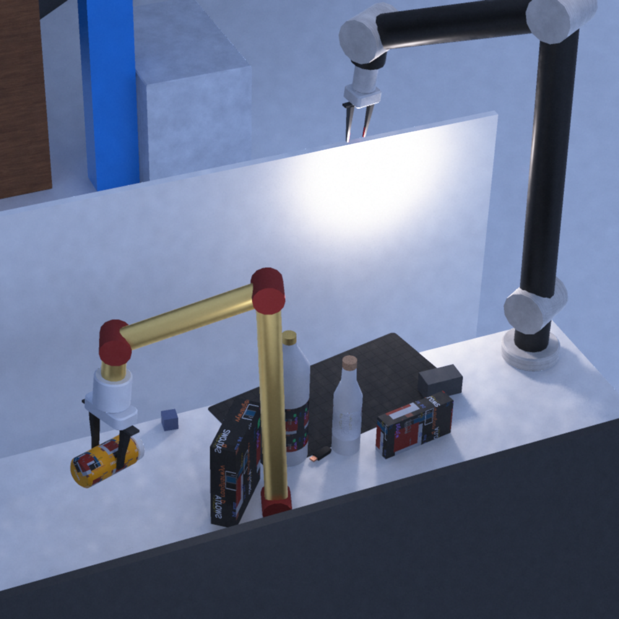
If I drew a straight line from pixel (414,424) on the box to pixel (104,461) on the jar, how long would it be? The Euclidean distance from pixel (414,424) on the box to pixel (104,461) on the jar measures 2.4 feet.
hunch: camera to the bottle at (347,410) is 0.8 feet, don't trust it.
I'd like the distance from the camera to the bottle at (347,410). In camera coordinates, the bottle at (347,410) has a depth of 11.8 feet.
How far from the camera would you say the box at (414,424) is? The camera is separated from the box at (414,424) by 12 feet.
